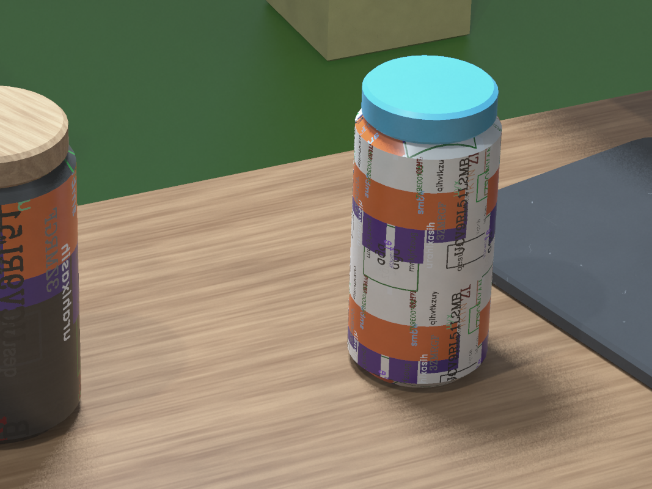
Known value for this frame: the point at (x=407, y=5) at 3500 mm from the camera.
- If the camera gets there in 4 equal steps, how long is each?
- 875 mm
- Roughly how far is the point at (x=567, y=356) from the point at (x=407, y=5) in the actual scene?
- 2246 mm
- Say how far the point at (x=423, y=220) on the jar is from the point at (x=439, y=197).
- 13 mm
